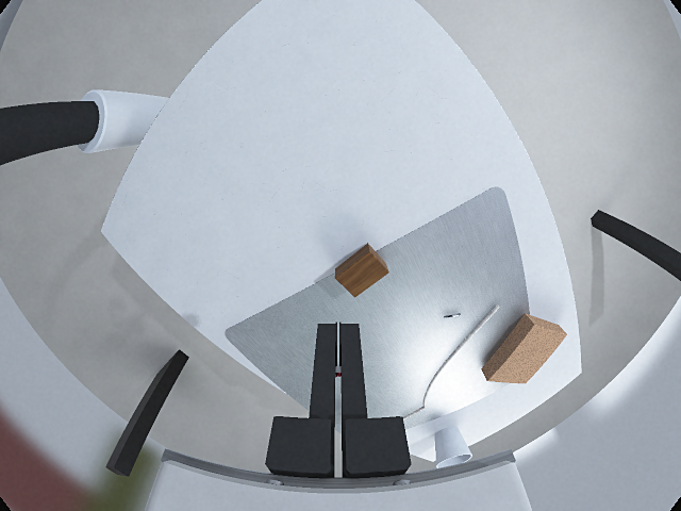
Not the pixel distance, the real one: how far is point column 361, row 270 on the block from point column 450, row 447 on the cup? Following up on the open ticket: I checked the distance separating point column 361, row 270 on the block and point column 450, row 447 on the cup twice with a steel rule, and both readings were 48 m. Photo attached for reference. 48 m can't be right. It looks like about 48.3 cm.
